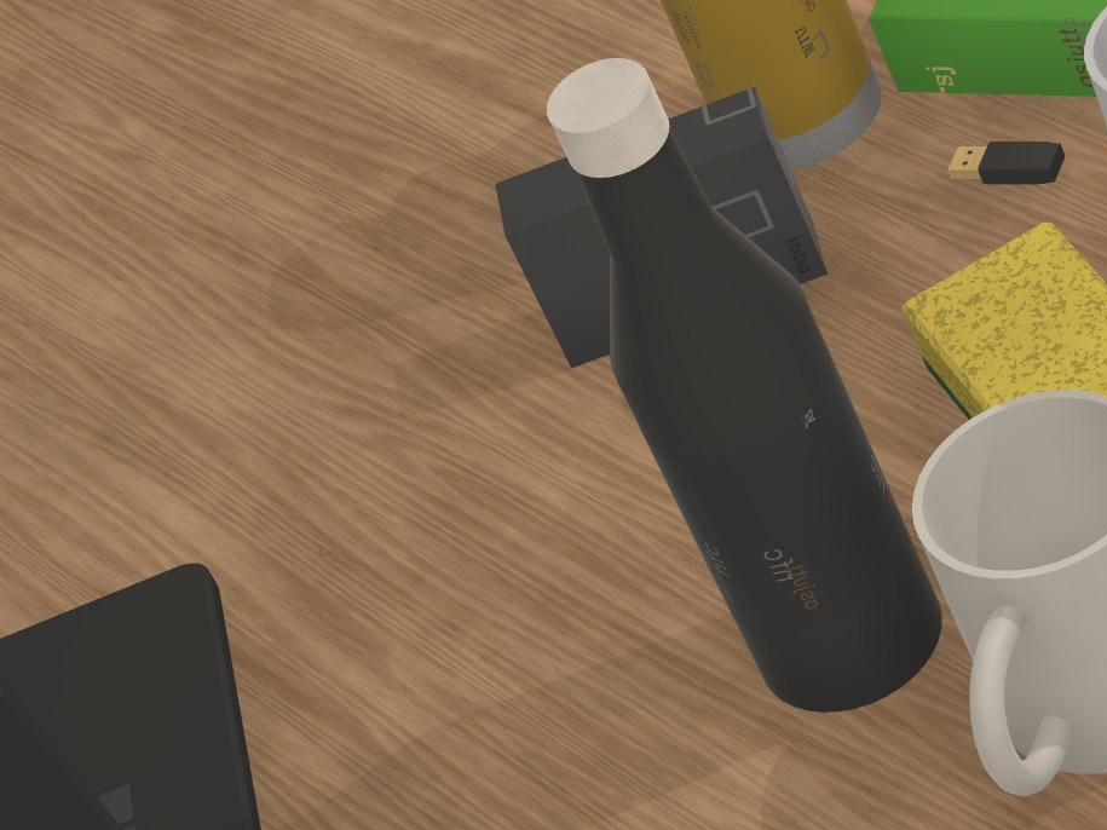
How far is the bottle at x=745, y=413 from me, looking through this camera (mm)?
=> 1203 millimeters
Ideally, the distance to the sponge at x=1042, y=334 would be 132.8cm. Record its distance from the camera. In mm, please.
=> 1333 millimeters
